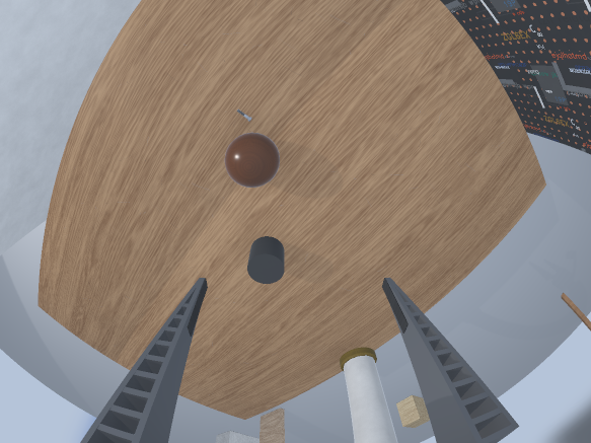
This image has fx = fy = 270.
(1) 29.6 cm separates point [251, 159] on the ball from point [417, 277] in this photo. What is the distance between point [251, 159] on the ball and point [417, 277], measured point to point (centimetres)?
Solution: 29.6 cm
